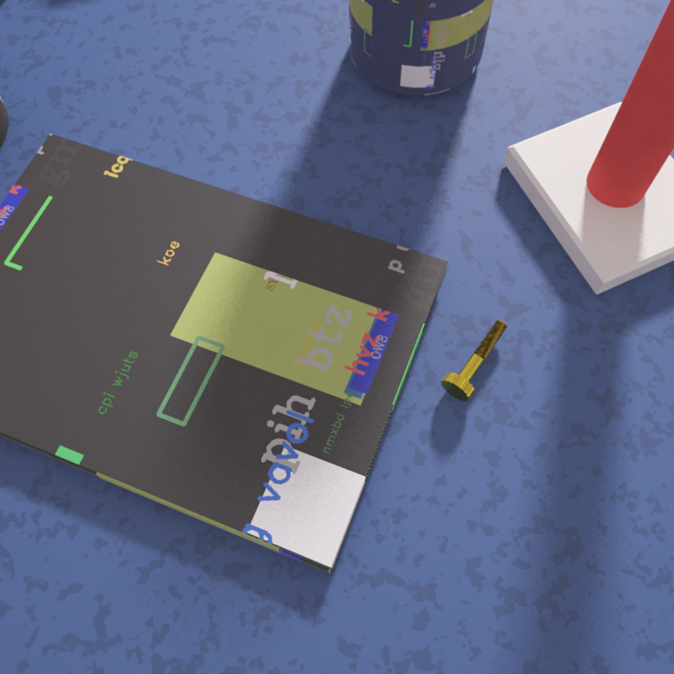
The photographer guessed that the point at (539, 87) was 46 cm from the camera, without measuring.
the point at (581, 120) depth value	35.7 cm
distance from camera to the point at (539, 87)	38.6 cm
